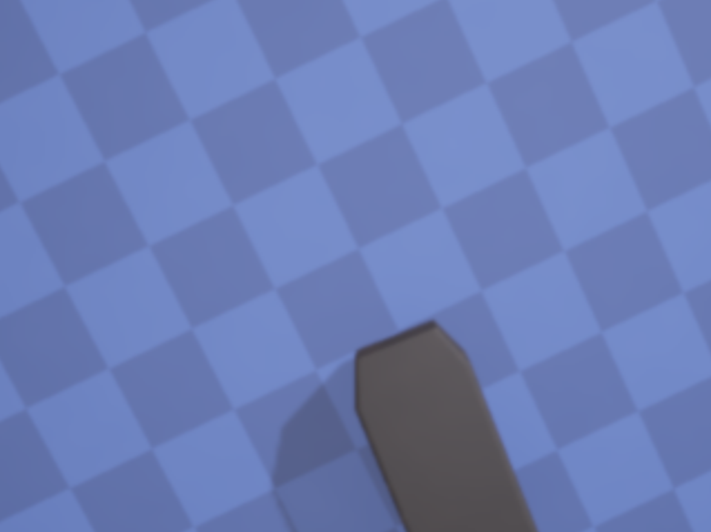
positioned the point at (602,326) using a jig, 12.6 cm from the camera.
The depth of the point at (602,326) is 12.6 cm.
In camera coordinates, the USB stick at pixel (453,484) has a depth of 12 cm.
